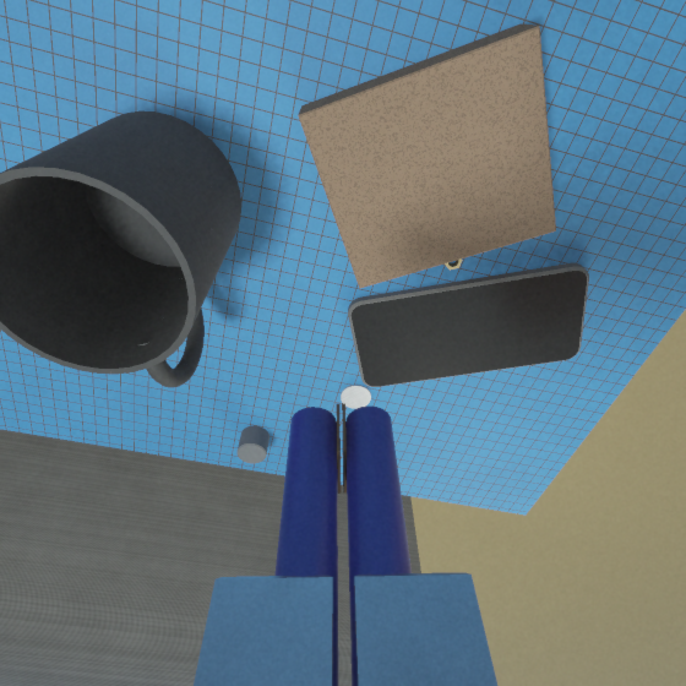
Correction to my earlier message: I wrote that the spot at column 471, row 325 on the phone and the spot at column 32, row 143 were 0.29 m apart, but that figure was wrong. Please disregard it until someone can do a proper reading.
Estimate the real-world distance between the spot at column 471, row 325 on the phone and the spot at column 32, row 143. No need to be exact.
It's about 0.28 m.
